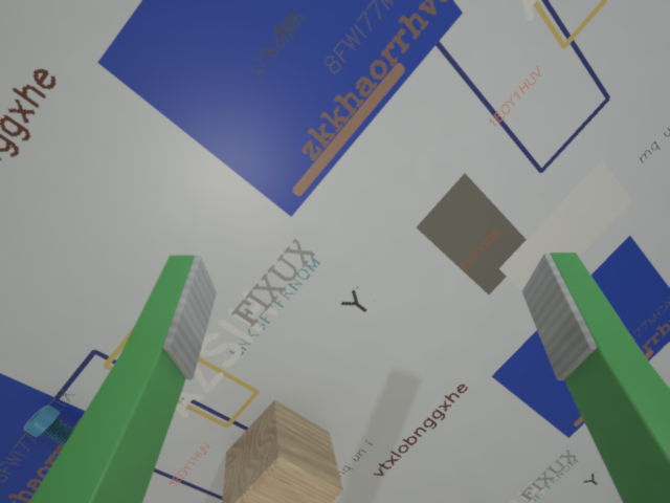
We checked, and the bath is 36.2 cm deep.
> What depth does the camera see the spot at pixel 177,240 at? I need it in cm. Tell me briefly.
The camera is separated from the spot at pixel 177,240 by 12.4 cm.
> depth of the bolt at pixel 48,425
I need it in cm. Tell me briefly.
The z-distance from the camera to the bolt at pixel 48,425 is 12.7 cm.
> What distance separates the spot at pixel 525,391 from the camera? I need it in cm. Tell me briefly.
Relative to the camera, the spot at pixel 525,391 sits at a depth of 17.9 cm.
